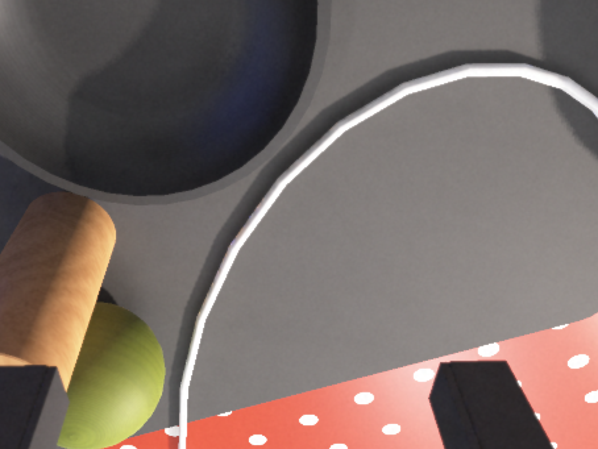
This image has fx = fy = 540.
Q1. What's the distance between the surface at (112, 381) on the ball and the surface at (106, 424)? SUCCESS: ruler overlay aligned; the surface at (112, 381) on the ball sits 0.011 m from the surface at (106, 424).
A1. 0.011 m

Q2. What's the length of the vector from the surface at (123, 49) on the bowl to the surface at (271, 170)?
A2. approx. 0.043 m

